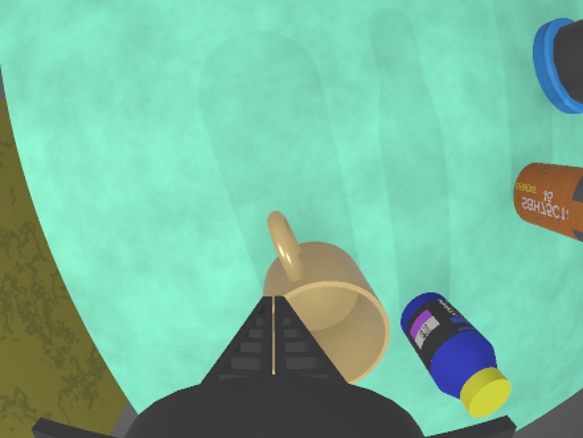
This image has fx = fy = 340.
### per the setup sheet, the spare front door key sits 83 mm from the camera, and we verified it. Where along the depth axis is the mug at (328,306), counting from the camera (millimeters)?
around 259 mm

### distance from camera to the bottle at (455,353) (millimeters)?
around 186 mm

